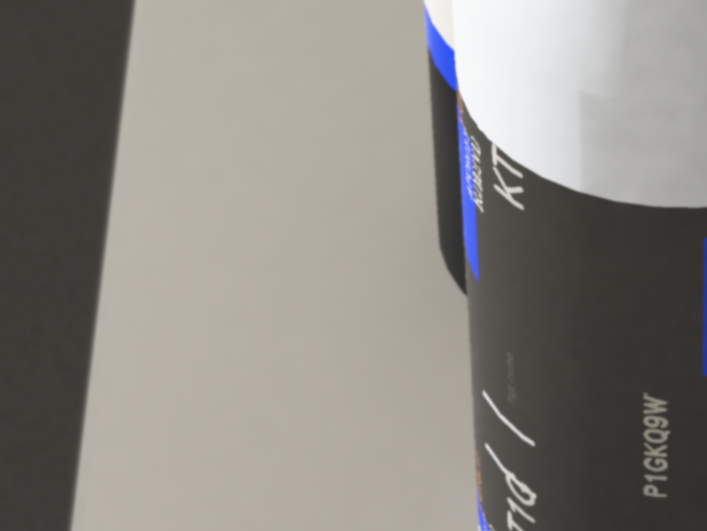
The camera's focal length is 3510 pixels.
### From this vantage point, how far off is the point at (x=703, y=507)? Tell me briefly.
Estimated at 43.4 cm.

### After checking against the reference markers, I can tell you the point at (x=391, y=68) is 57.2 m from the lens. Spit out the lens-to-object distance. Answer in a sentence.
I think there's been a mix-up: it looks like 57.2 cm, not 57.2 m.

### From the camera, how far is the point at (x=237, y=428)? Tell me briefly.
51.1 cm or so.

